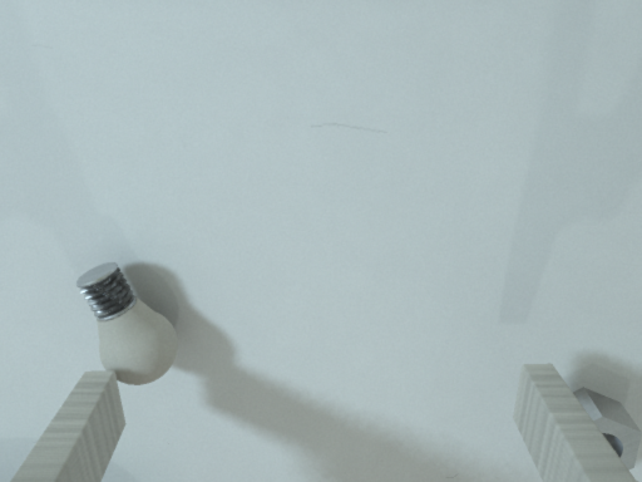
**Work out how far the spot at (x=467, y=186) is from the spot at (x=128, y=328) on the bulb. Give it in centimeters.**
about 9.9 centimetres

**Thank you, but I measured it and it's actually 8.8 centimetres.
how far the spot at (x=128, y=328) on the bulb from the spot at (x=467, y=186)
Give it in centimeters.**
8.8 centimetres

